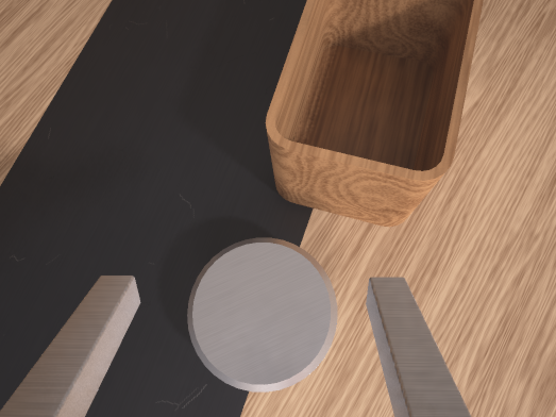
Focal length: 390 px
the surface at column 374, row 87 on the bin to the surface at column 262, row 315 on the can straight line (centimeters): 18.9
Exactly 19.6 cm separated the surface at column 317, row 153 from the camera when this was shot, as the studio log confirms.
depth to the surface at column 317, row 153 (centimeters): 19.6
